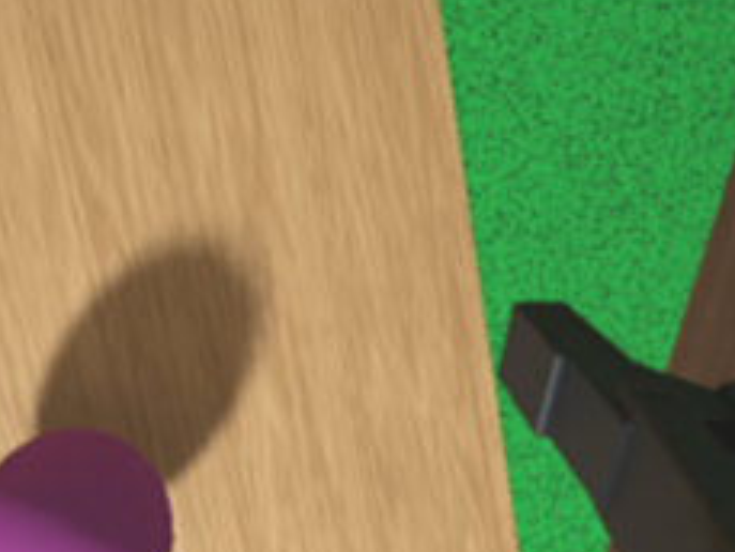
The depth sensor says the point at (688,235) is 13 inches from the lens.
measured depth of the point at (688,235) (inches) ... 13
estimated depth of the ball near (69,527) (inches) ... 7.8
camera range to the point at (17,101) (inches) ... 9.1
